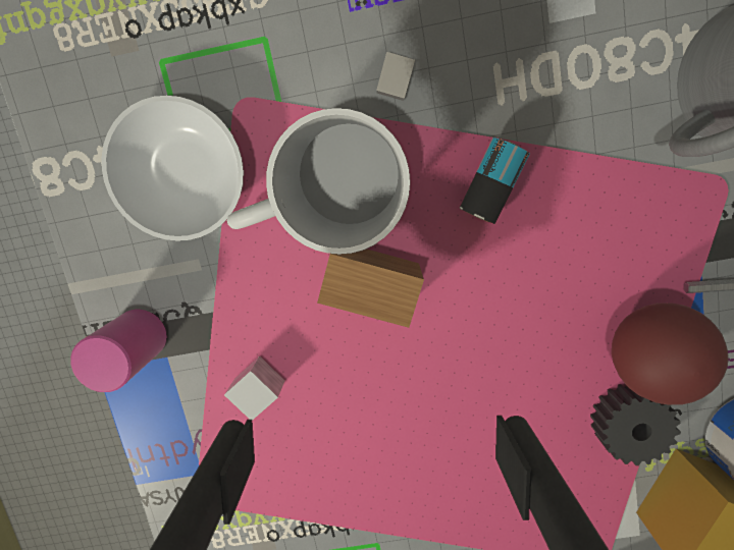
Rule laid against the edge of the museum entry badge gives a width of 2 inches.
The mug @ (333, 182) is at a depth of 13.8 inches.
